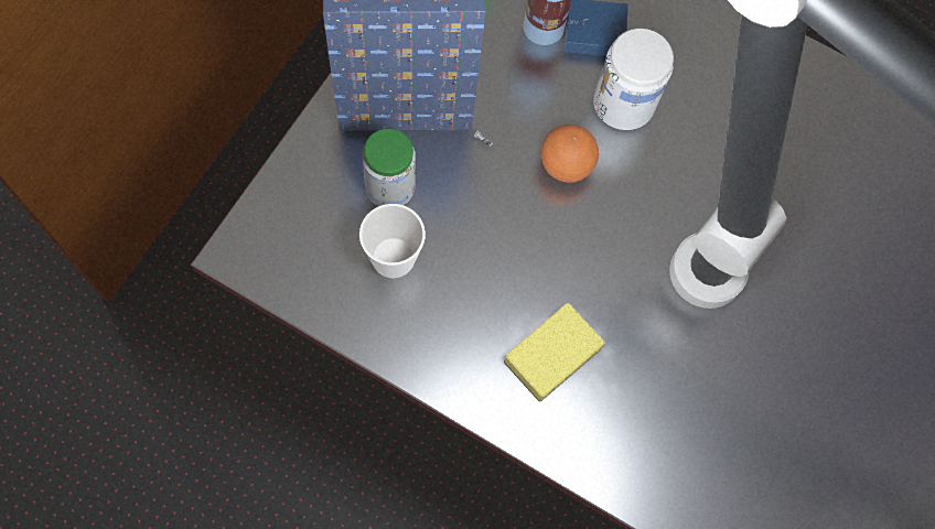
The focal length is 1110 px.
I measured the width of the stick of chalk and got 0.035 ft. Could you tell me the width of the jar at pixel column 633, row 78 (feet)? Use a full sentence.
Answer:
The physical width of the jar at pixel column 633, row 78 comes out to 0.3 ft.
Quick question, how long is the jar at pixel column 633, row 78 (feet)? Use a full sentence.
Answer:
The true length of the jar at pixel column 633, row 78, not its pixel size, is 0.5 ft.
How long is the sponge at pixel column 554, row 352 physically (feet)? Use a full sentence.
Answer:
The overall length of the sponge at pixel column 554, row 352 works out to 0.4 ft.
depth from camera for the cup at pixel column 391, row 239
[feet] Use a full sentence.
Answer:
The camera sees the cup at pixel column 391, row 239 at a depth of 4.9 ft.
